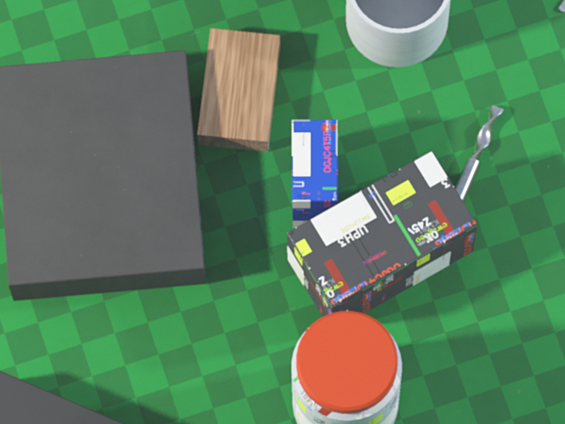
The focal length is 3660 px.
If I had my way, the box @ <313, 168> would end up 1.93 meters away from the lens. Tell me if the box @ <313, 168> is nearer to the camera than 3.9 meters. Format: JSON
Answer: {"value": true}
